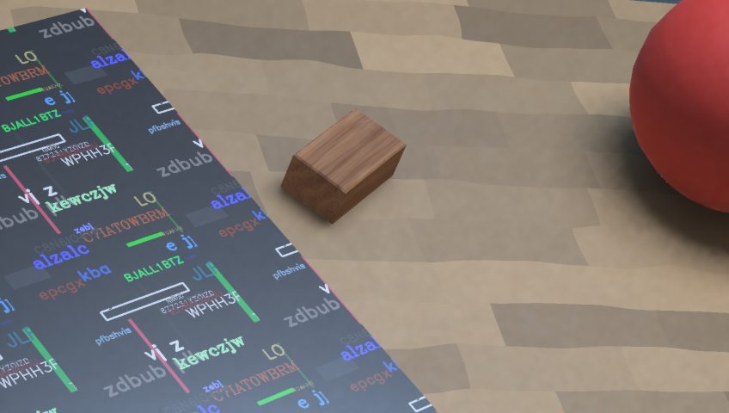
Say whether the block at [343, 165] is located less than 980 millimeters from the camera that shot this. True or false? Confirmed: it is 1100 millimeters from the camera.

False.

